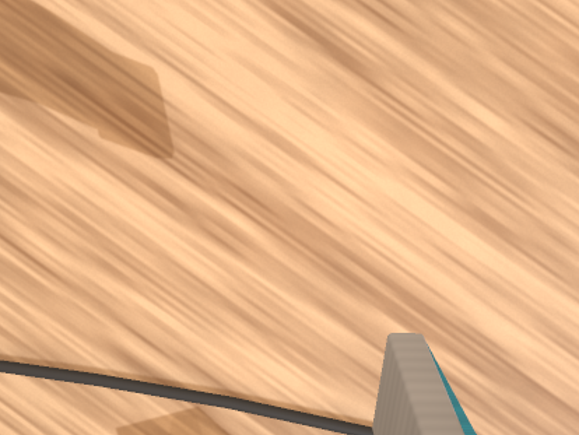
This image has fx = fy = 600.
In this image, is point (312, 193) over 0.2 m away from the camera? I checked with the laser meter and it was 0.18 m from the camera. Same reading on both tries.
No.
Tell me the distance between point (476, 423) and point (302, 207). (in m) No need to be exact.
It comes to 0.08 m.
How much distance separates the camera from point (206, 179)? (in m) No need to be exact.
The depth is 0.18 m.
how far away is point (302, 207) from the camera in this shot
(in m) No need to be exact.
That's 0.18 m.
